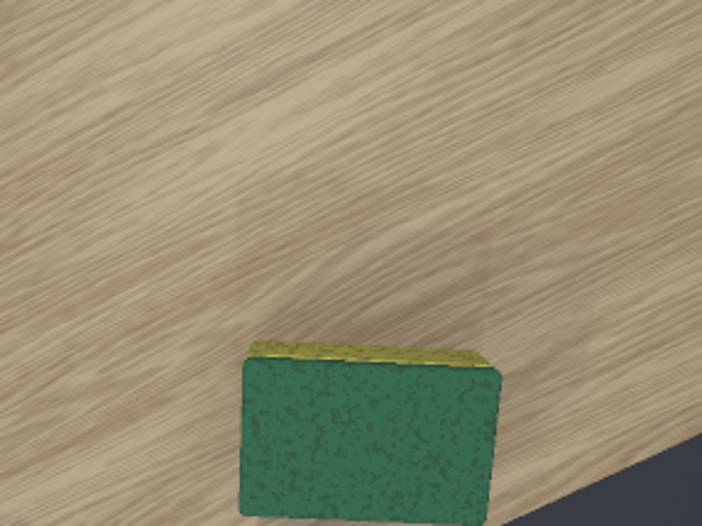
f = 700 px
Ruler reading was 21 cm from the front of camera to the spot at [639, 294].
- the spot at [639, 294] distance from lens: 21 cm
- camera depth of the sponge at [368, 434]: 18 cm
